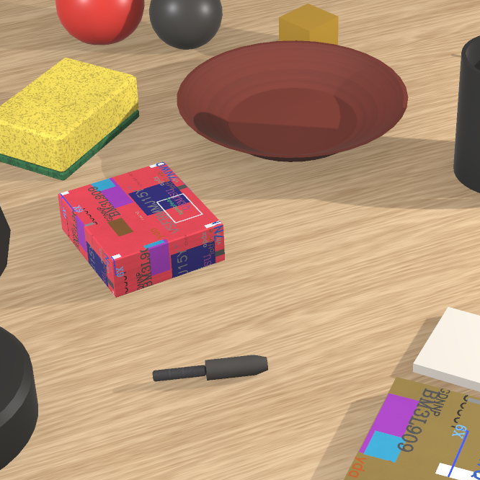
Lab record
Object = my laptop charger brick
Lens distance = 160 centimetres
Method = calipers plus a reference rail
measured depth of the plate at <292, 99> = 105.1 centimetres.
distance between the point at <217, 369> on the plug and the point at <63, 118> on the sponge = 25.8 centimetres.
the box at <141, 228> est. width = 8.3 centimetres.
